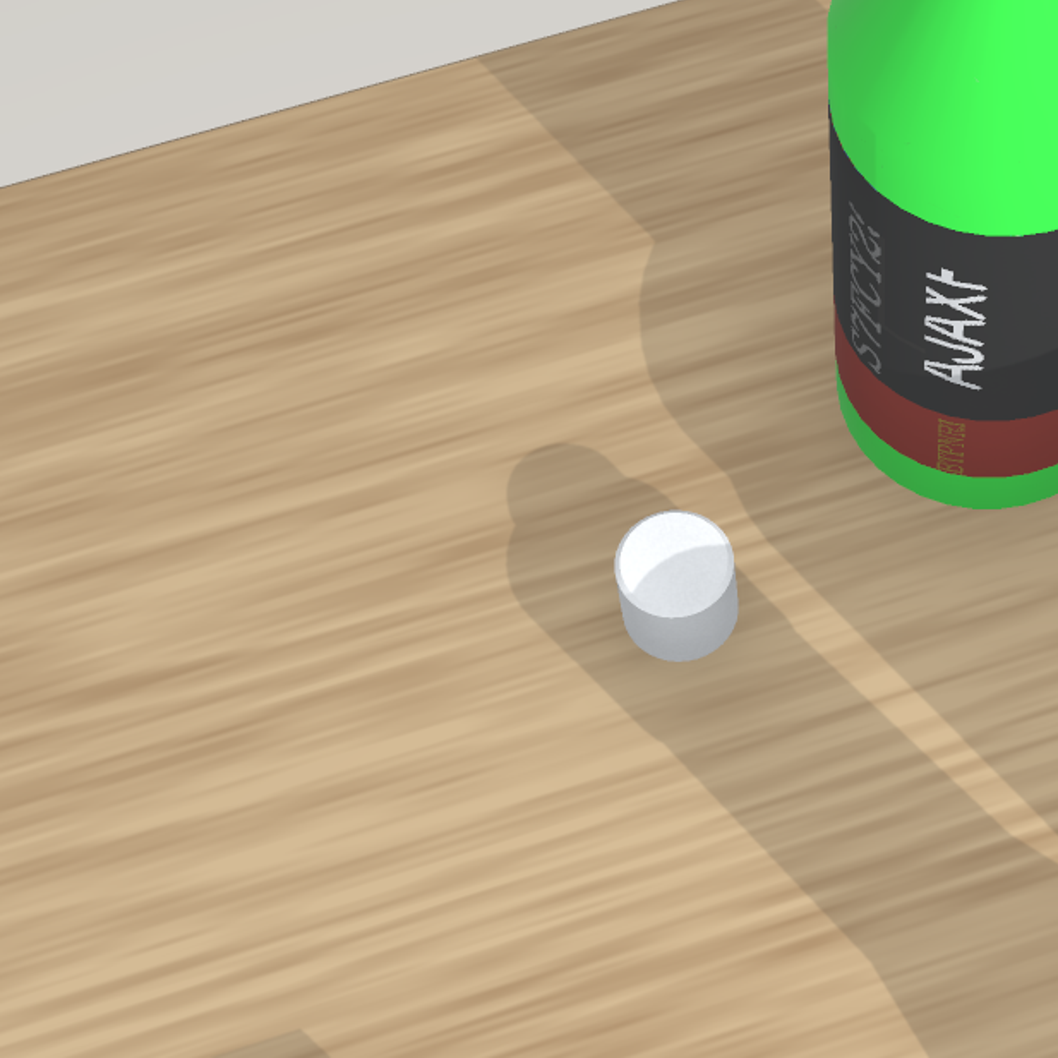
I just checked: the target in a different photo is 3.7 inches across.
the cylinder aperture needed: 0.9 inches
